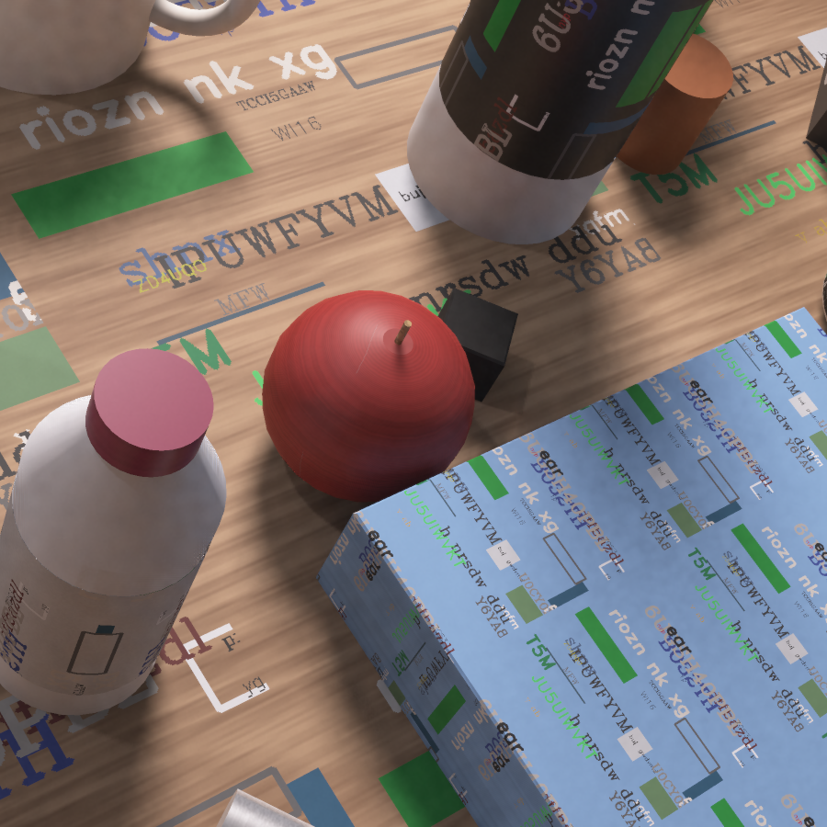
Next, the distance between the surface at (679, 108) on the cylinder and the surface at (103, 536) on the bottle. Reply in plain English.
Straight-line distance, the surface at (679, 108) on the cylinder to the surface at (103, 536) on the bottle: 34.7 centimetres.
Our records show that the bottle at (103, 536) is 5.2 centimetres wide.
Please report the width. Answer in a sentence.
In reality, the bottle at (103, 536) is 5.2 centimetres wide.
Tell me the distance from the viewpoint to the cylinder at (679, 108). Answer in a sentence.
The distance from the camera to the cylinder at (679, 108) is 68.5 centimetres.
